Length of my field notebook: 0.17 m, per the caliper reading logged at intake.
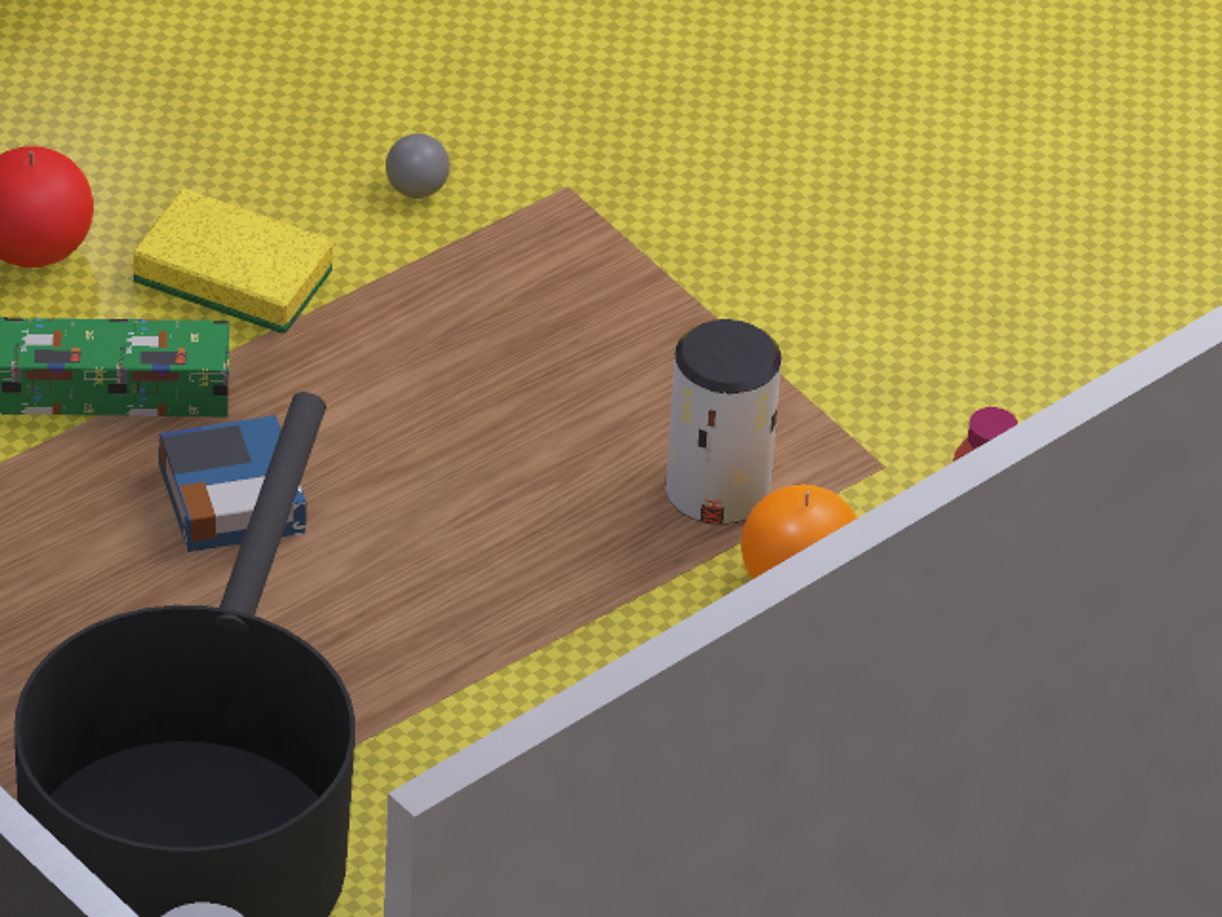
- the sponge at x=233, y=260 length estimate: 0.12 m
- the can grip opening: 0.06 m
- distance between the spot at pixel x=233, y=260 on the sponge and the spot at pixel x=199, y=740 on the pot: 0.41 m
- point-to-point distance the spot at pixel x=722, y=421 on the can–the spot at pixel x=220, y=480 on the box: 0.32 m
